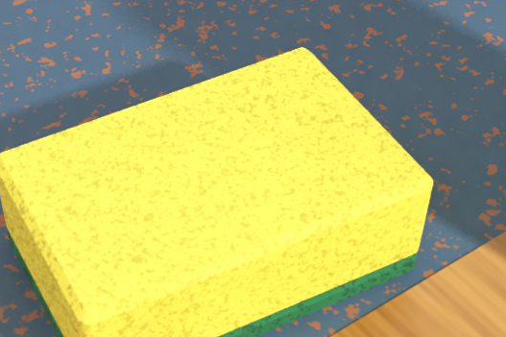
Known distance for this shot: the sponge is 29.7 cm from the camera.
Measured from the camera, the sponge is 29.7 cm away.
